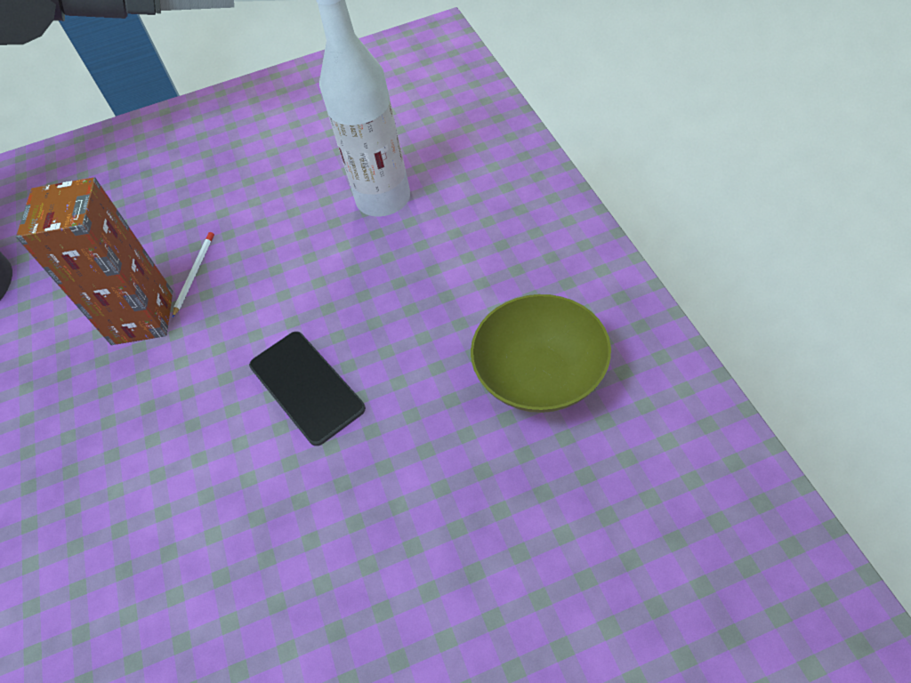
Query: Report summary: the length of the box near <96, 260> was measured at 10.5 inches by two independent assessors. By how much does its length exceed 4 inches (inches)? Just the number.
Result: 6.5
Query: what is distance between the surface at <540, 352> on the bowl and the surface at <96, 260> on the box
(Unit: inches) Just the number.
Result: 24.9
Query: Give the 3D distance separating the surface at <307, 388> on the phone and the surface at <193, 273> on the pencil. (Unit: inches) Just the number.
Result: 13
